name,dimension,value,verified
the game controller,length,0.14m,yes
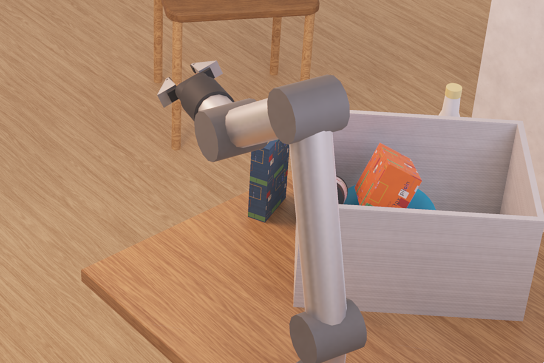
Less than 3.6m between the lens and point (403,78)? No.
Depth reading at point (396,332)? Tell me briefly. Somewhere near 2.2m.
